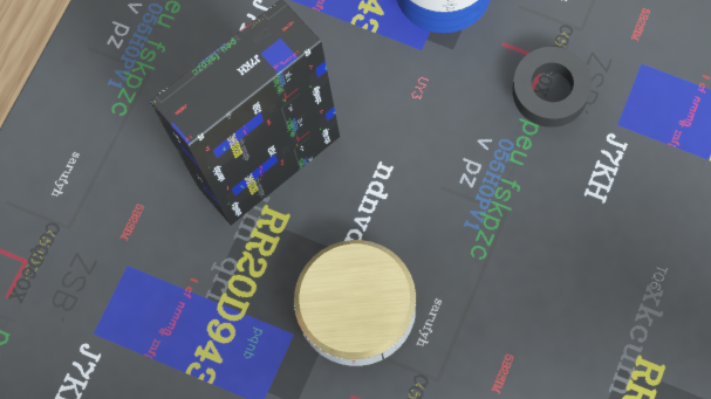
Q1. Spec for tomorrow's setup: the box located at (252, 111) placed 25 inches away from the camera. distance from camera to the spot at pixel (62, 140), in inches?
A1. ~40 inches

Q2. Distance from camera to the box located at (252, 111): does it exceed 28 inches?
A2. Yes

